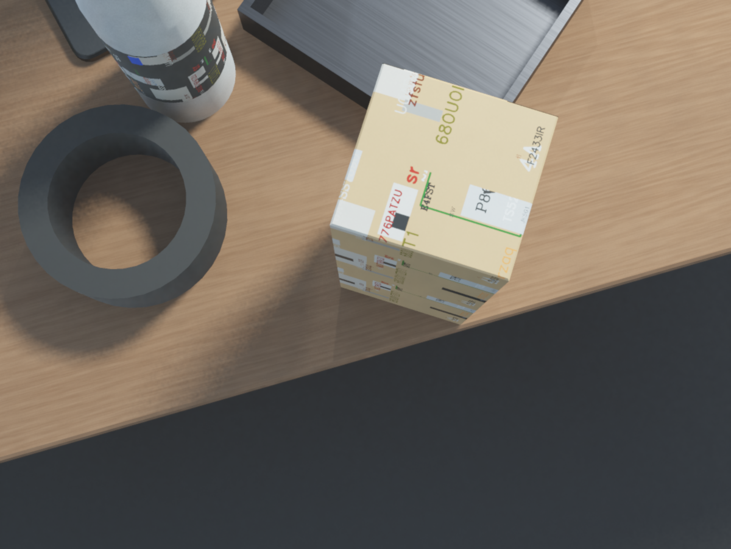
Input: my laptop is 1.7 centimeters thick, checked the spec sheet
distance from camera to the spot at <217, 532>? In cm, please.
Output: Roughly 139 centimeters.
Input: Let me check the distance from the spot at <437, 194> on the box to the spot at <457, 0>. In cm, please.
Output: Roughly 26 centimeters.
